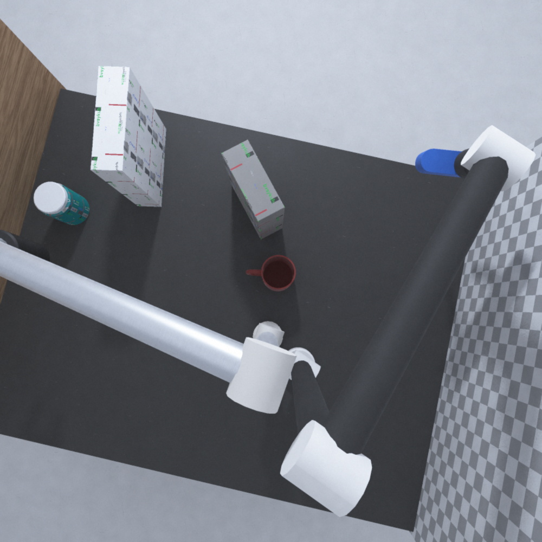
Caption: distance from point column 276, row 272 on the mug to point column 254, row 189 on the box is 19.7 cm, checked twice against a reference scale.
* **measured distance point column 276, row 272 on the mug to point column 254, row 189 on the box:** 19.7 cm.
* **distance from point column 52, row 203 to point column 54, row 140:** 17.8 cm.
